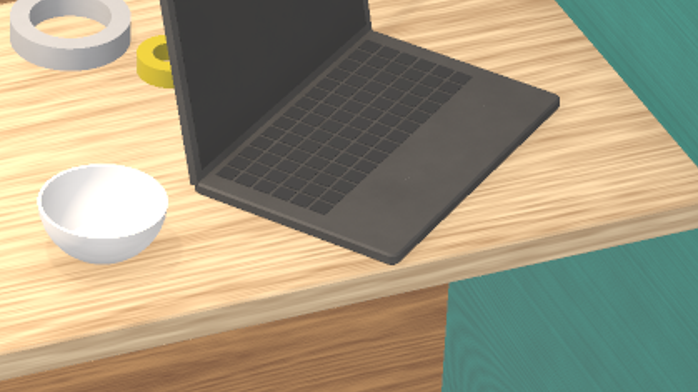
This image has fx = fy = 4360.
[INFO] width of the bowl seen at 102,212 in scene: 0.11 m
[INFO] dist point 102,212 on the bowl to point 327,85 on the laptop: 0.29 m
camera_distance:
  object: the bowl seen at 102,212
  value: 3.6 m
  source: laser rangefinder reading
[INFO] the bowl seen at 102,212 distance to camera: 3.6 m
